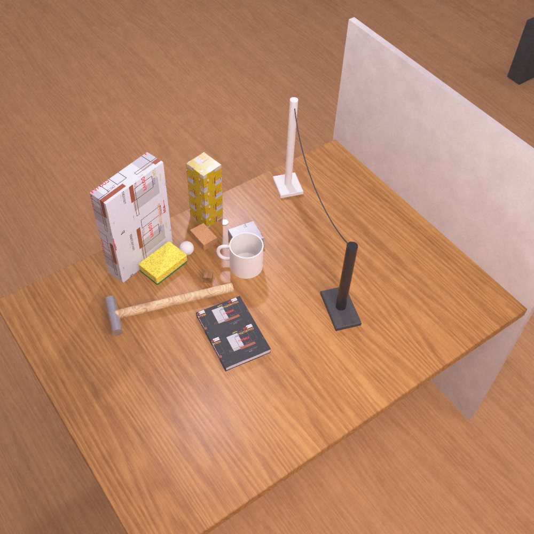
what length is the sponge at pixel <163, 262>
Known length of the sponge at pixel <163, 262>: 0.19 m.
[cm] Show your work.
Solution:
True size ≈ 19.0 cm (your figure)
There's nothing to calculate: the length is 19.0 cm.
